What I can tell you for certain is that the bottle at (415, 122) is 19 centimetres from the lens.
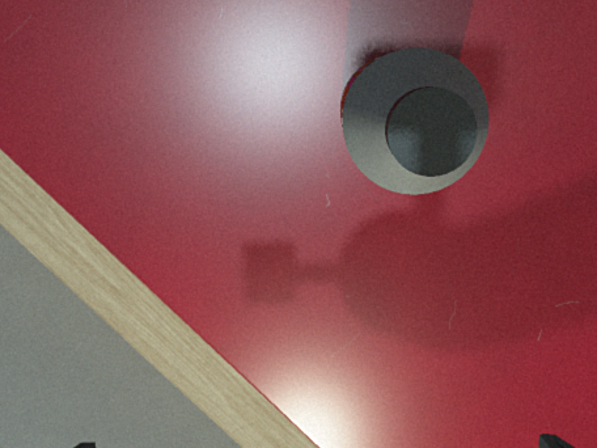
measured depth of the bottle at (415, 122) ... 19 centimetres
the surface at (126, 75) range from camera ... 32 centimetres
